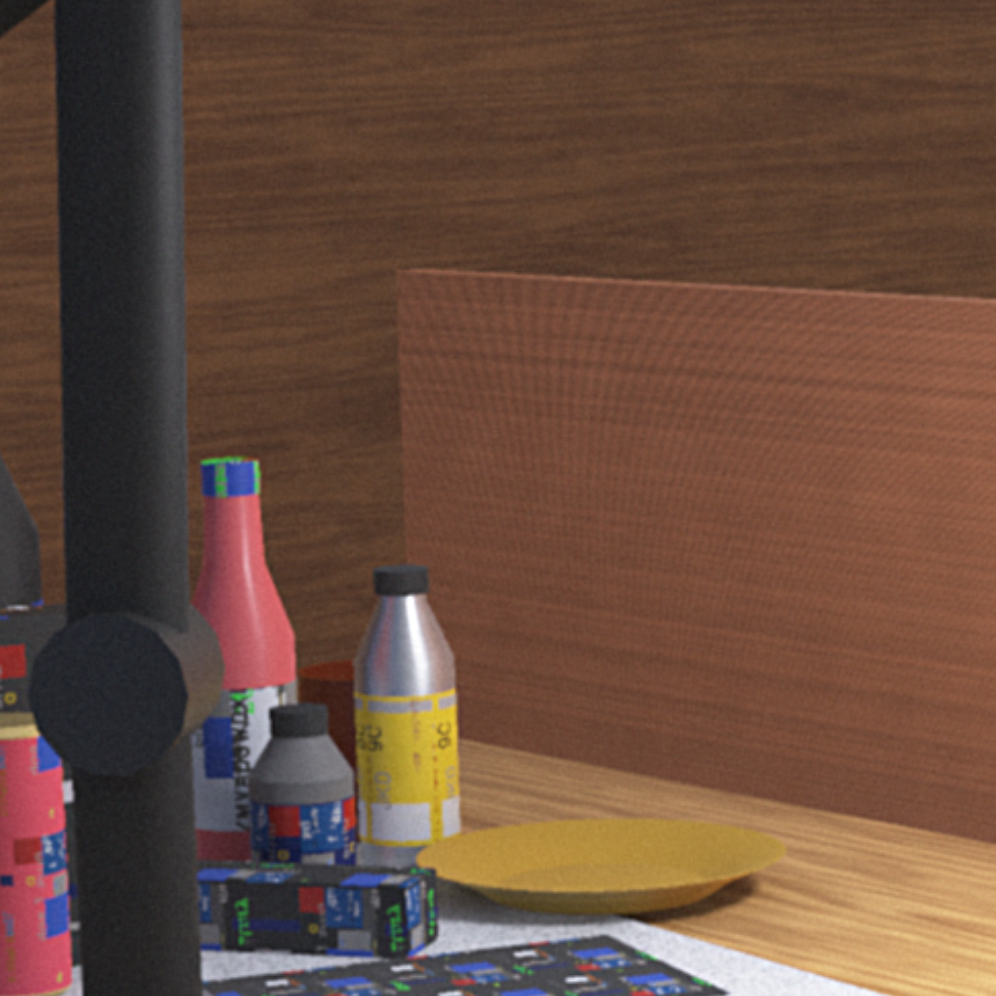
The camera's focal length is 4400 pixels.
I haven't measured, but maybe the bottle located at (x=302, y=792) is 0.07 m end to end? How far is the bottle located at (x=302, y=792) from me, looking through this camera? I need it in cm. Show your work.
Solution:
True size ≈ 8.0 cm
Opposite edges: (302, 703), (302, 861)
Size in pixels = 861 − 703 = 158 px
Depth = focal length × true size / size in pixels = 4400 × 8.0 / 158 = 222.8 cm
